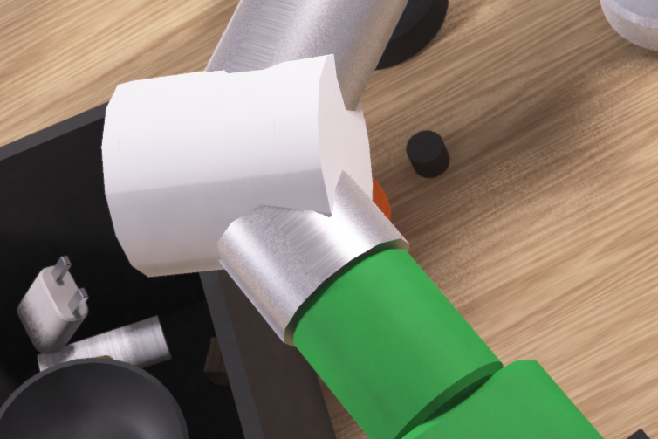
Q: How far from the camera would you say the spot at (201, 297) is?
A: 45 inches, roughly.
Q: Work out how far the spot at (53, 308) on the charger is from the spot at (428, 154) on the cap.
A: 11 inches
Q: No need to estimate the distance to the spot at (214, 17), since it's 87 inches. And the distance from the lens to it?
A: I'll go with the given 87 inches.
